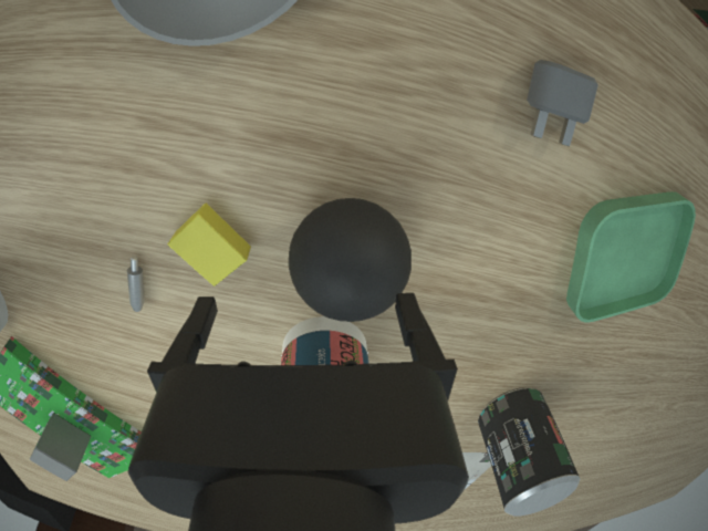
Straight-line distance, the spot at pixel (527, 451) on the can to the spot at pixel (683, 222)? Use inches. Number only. 9.5
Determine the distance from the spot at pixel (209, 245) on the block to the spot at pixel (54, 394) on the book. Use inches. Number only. 10.6
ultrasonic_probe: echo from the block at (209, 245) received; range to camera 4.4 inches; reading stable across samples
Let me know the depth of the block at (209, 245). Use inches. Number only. 4.4
